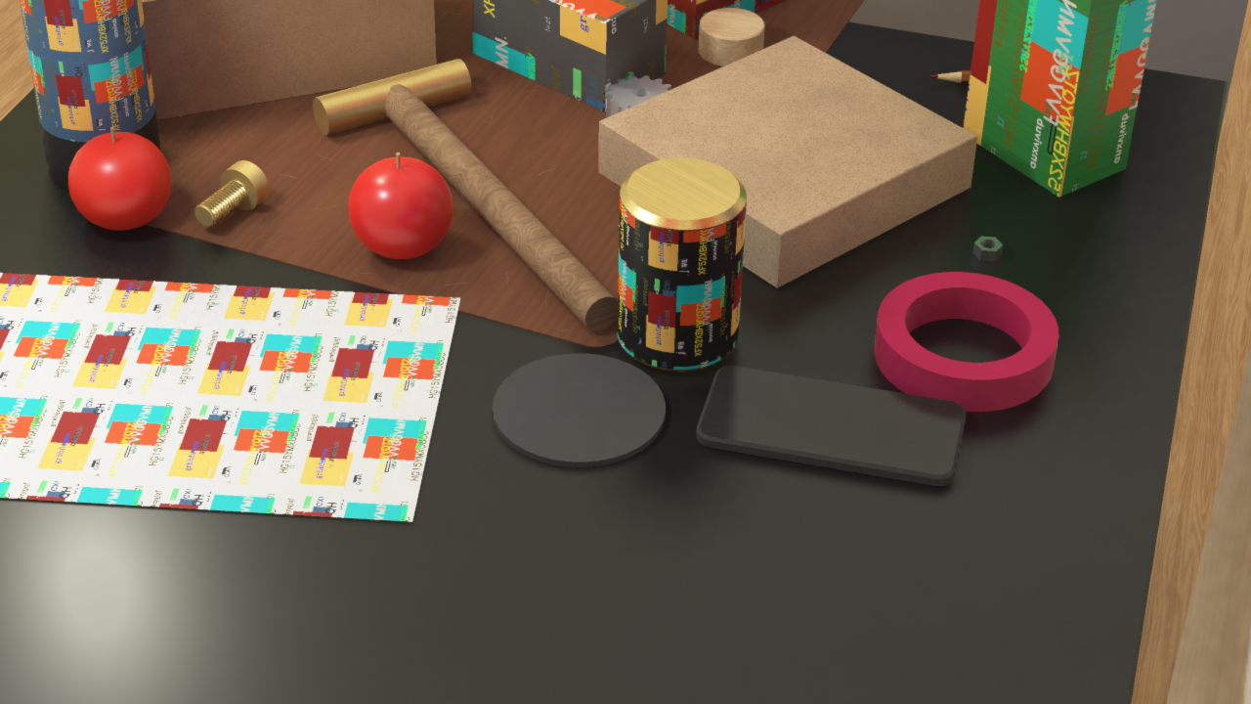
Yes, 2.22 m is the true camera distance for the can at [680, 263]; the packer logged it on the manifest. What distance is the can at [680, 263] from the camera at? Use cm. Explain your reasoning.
Depth ≈ 222.0 cm, as given
No estimate is needed, so the answer is 222.0 cm.
